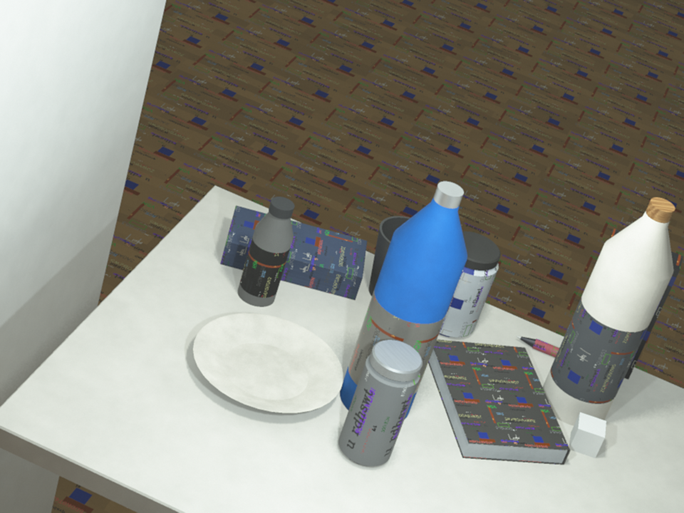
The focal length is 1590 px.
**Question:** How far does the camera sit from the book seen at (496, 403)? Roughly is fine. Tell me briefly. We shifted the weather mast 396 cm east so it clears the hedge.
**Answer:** The distance from the camera to the book seen at (496, 403) is 194 cm.

